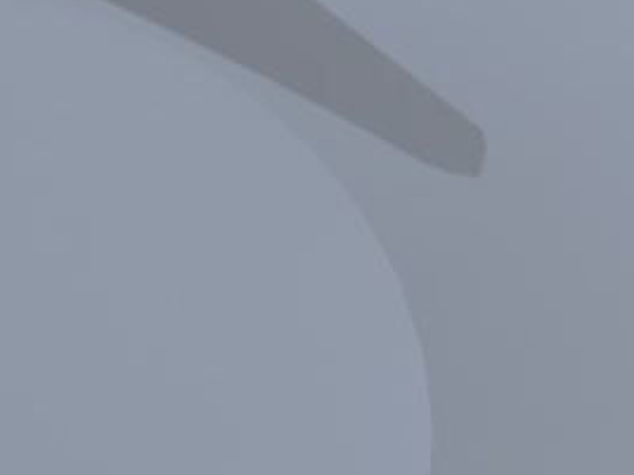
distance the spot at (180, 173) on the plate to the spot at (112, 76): 1.2cm
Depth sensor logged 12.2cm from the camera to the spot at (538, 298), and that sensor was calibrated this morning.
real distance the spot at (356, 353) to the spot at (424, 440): 1.3cm
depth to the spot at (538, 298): 12.2cm
